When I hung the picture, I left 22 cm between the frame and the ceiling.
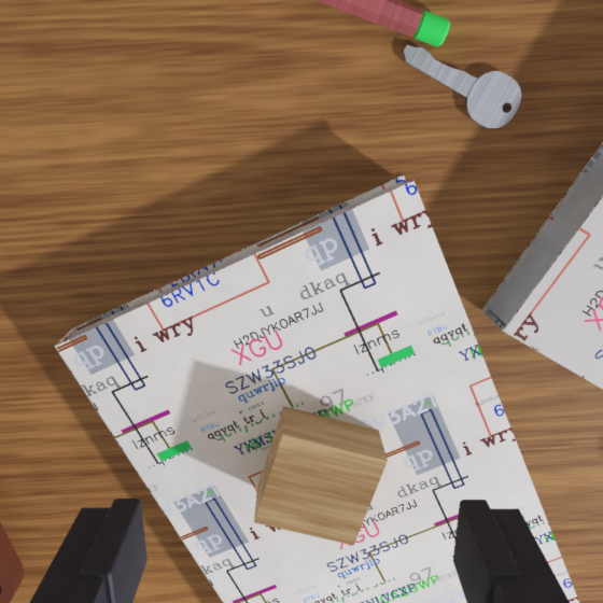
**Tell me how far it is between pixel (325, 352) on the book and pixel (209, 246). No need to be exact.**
Straight line: 7 cm.

